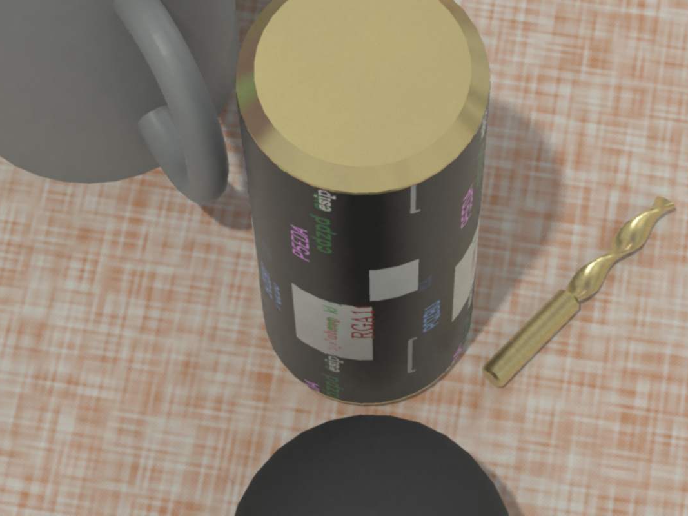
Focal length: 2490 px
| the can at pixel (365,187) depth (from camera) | 507 millimeters |
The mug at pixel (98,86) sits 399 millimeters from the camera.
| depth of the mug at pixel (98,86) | 399 millimeters |
